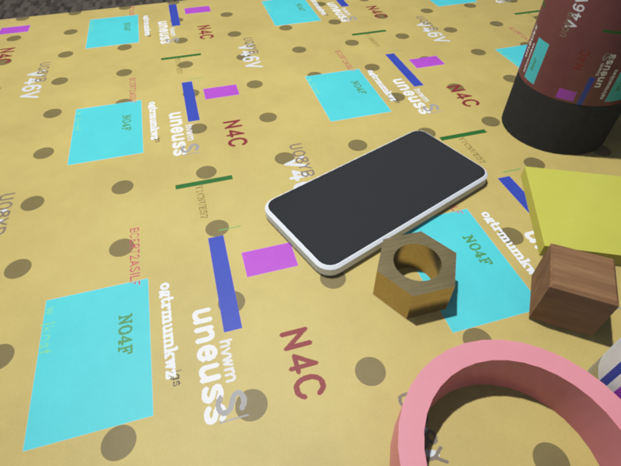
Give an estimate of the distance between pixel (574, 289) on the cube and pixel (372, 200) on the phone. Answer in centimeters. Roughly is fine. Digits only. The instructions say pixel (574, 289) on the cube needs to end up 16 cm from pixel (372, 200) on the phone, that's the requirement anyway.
12
